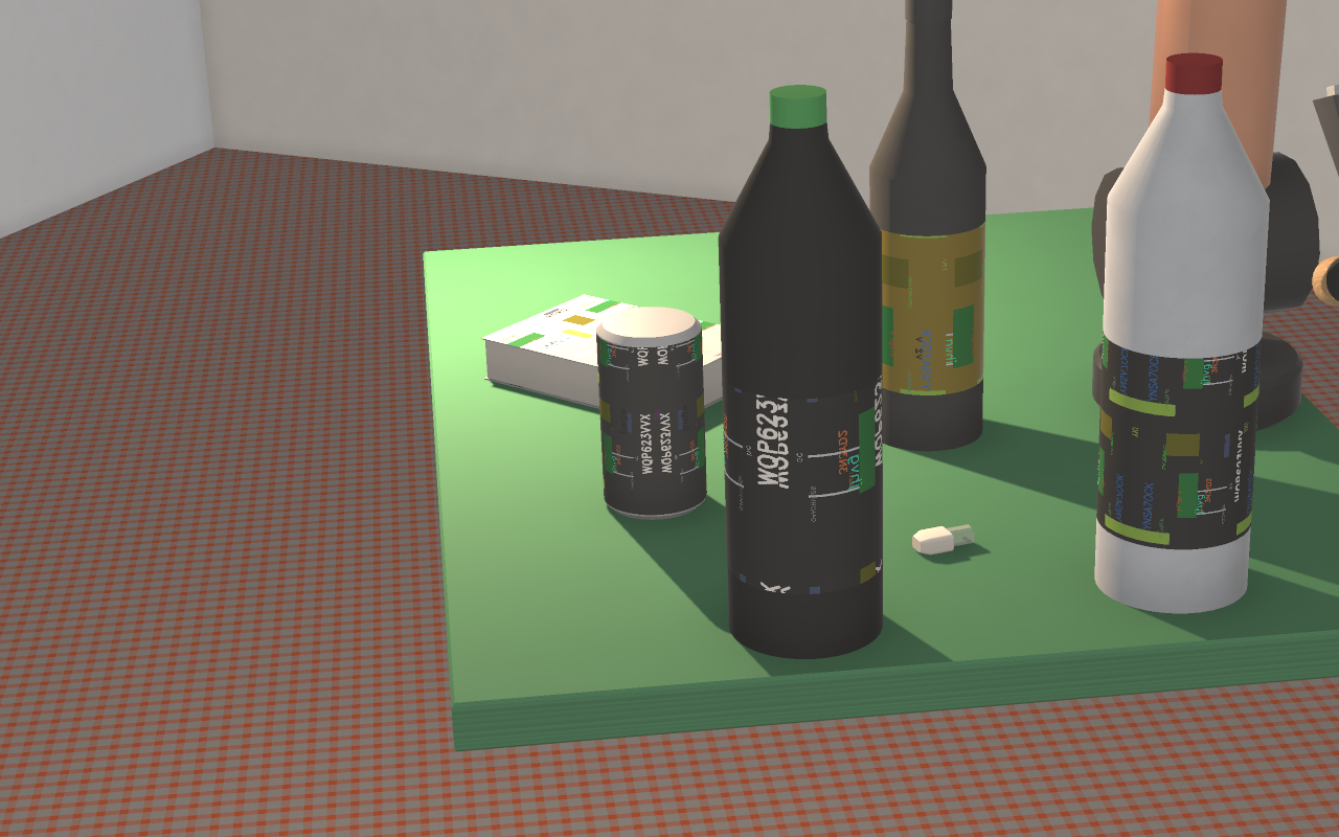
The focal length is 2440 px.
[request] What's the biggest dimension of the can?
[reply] 0.13 m.
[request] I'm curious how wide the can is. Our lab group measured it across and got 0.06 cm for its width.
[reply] It looks closer to 0.06 m, so I'd double-check that 0.06 cm.
